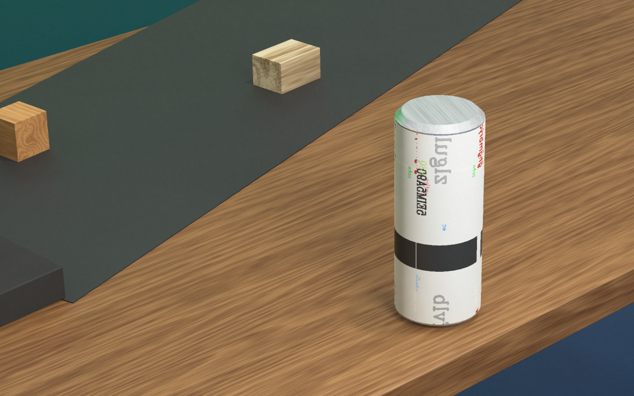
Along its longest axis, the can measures 0.14 metres.
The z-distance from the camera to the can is 1.026 metres.
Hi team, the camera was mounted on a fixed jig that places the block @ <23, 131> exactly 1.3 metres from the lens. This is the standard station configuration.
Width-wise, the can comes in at 0.053 metres.
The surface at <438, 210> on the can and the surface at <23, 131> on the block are 0.396 metres apart.
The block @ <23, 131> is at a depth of 1.3 metres.
